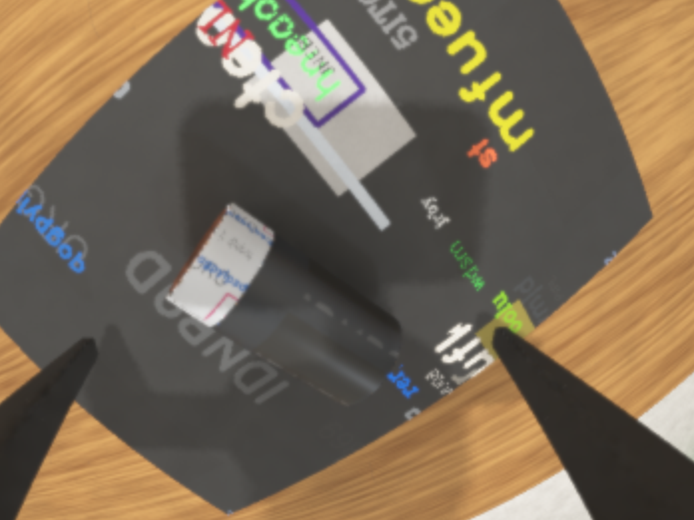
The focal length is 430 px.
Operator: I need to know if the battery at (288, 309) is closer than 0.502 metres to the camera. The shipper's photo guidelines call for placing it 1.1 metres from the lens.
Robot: Yes.
